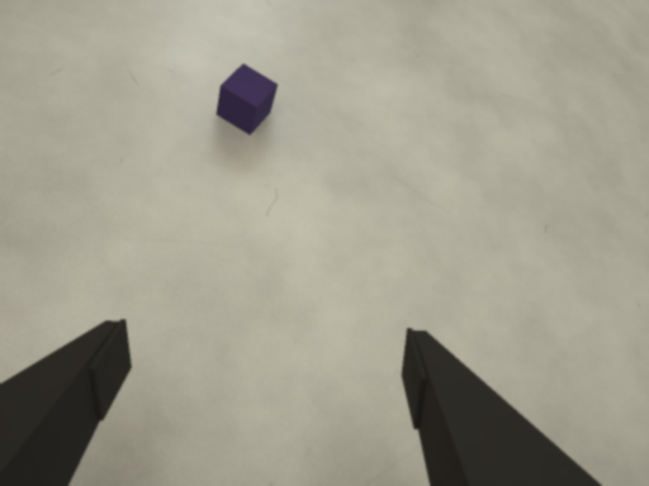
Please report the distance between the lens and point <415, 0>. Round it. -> Roughly 14 in
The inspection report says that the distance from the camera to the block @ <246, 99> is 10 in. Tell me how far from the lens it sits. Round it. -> 10 in
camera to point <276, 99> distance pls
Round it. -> Roughly 11 in
